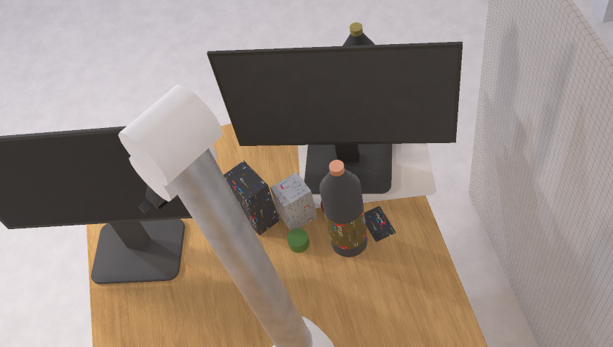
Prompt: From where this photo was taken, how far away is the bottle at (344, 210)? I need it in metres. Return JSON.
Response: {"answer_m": 1.45}

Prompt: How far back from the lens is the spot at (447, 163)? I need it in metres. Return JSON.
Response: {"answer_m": 2.61}

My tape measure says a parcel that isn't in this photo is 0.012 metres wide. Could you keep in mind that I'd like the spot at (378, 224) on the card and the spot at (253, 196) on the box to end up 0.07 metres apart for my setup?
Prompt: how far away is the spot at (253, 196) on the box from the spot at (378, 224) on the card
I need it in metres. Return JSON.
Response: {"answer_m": 0.32}

